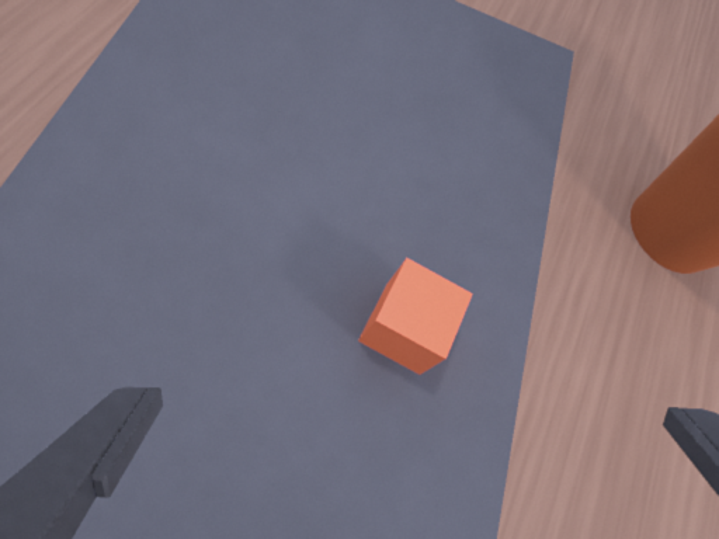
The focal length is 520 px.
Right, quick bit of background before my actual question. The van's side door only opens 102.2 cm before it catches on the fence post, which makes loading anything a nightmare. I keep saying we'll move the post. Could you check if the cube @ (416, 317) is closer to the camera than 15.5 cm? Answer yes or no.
no

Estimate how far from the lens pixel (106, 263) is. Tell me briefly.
Seen from the camera, pixel (106, 263) lies at a depth of 23.5 cm.

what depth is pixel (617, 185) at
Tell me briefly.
The range from the camera to pixel (617, 185) is 32.4 cm.

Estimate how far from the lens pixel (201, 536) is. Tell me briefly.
Pixel (201, 536) is at a depth of 20.2 cm.

